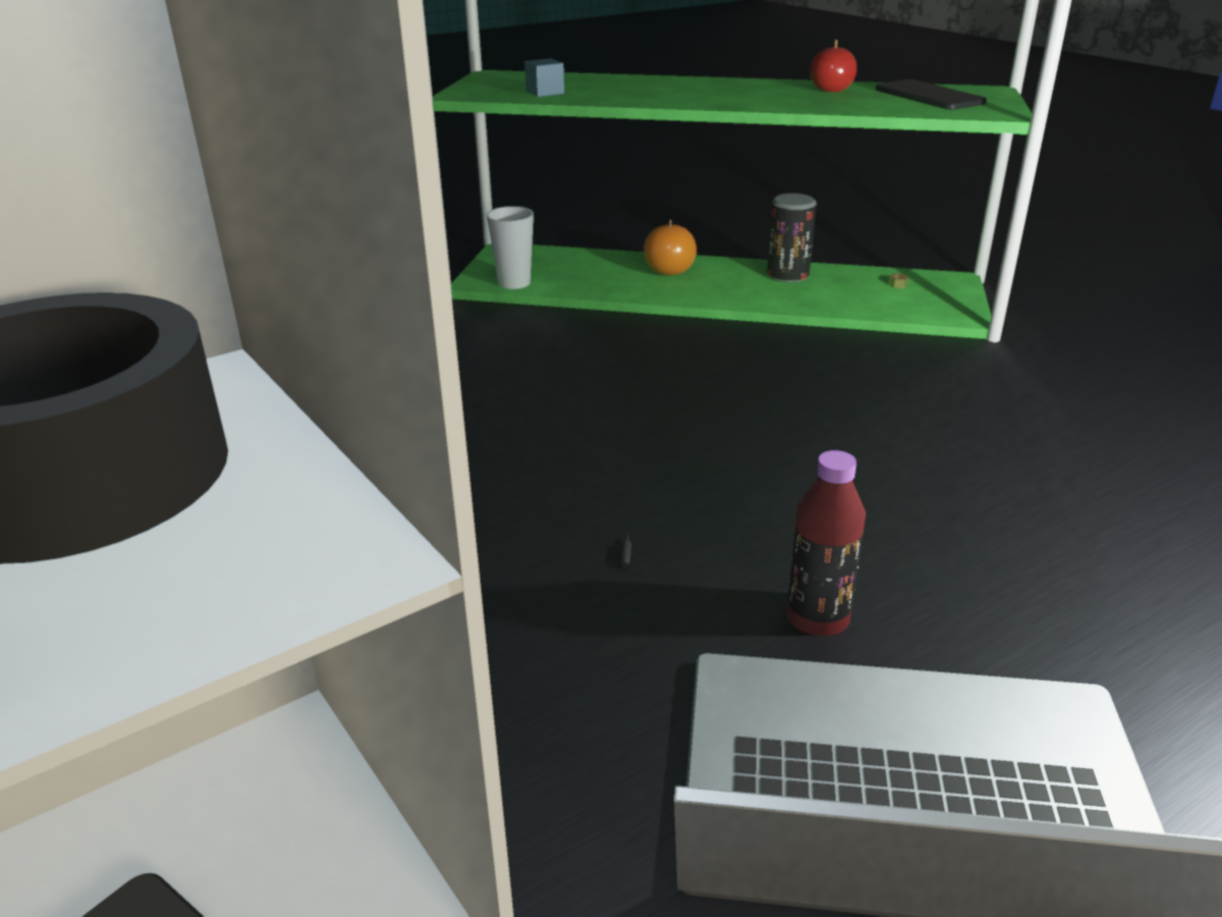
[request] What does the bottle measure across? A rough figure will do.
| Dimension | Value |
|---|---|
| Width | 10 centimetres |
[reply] 10 centimetres
